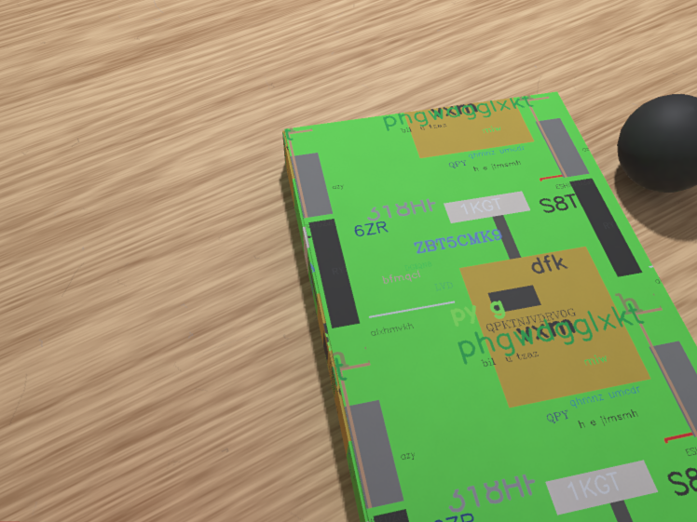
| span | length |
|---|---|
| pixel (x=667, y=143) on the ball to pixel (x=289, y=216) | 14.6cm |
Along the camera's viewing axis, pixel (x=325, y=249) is 20.9cm out.
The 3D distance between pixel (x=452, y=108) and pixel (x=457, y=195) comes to 4.5cm.
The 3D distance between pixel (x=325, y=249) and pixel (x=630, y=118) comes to 13.5cm.
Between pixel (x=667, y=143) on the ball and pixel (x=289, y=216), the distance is 14.6cm.
